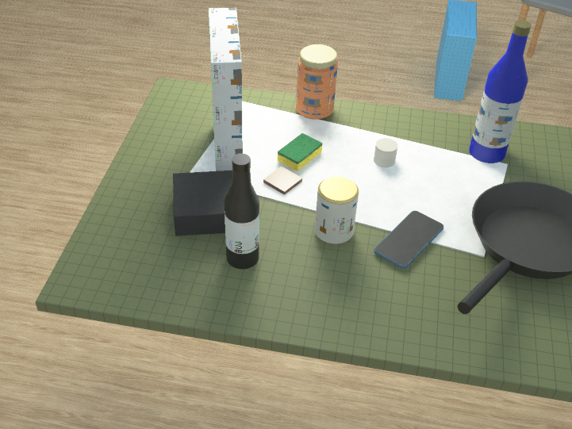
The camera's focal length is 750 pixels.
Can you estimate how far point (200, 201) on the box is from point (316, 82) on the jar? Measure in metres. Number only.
0.4
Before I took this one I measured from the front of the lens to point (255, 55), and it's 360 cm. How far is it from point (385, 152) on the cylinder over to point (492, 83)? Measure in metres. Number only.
0.25
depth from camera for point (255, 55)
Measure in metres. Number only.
3.6
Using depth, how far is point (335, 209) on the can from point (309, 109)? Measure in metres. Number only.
0.41
